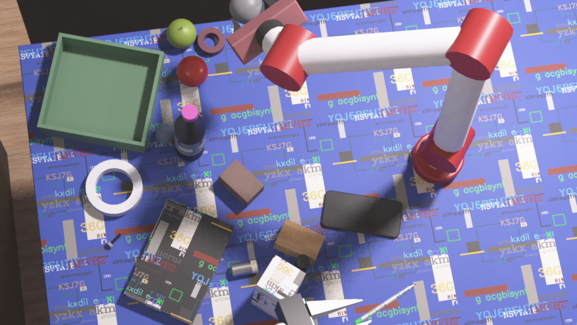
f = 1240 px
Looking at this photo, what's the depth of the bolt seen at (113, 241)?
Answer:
approximately 246 centimetres
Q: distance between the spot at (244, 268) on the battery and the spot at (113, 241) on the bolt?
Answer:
approximately 27 centimetres
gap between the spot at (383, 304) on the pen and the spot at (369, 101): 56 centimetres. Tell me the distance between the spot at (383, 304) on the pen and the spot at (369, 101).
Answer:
56 centimetres
